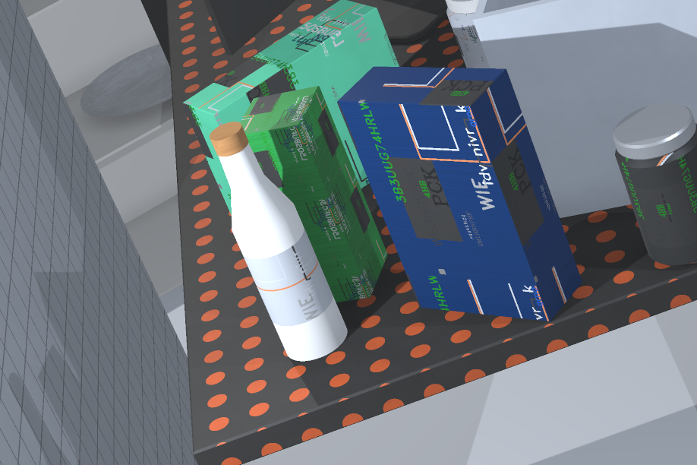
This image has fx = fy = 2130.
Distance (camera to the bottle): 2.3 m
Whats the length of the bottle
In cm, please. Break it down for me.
Distance from the camera ≈ 230.0 cm (as stated)
Edges: (222, 124), (323, 355)
Span in the image = √((323 − 222)² + (355 − 124)²) = 252 px
Actual span = distance from the camera × span in the image / focal length = 230.0 × 252 / 2130 = 27.2 cm
